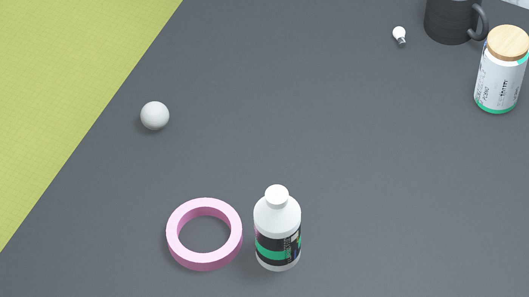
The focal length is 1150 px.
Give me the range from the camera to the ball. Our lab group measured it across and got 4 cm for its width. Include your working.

Real size ≈ 4.0 cm (from the question)
Opposite edges: (140, 115), (169, 115)
Size in pixels = 169 - 140 = 29 px
Distance from the camera = focal length × real size / size in pixels = 1150 × 4.0 / 29 = 158.6 cm
